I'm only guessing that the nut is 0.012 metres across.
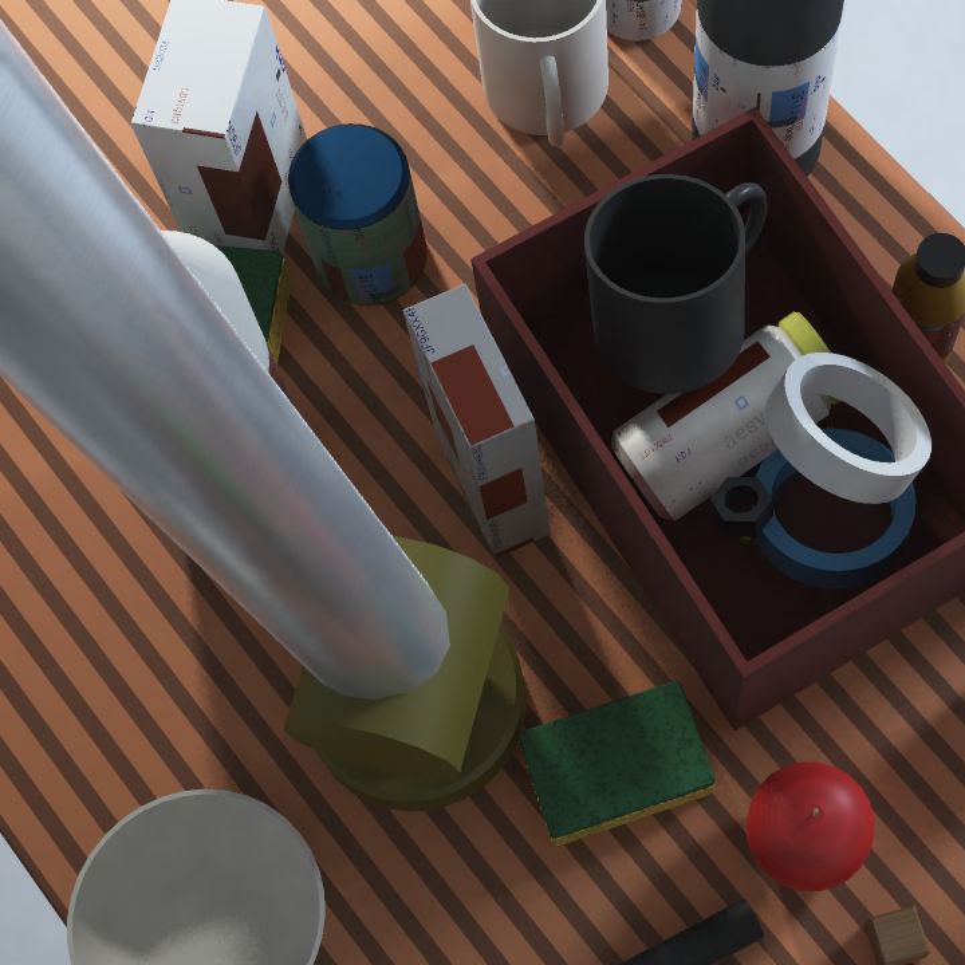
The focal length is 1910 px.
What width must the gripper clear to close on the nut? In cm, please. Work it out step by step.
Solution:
Distance from the camera ≈ 113.6 cm
Endpoints: (712, 507), (772, 507)
Size in the image = 772 - 712 = 60 px
True size = distance from the camera * size in the image / focal length = 113.6 * 60 / 1910 = 3.6 cm
